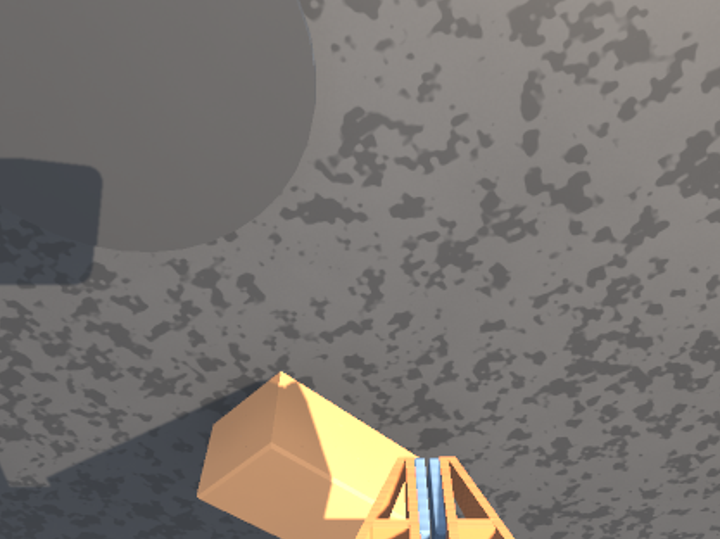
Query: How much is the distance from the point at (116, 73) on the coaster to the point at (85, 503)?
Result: 18.1 cm.
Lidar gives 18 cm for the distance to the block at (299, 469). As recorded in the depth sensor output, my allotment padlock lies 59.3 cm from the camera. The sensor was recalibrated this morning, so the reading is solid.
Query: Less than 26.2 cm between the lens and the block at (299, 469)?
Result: Yes.
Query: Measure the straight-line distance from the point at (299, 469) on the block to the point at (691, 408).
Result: 13.4 cm.
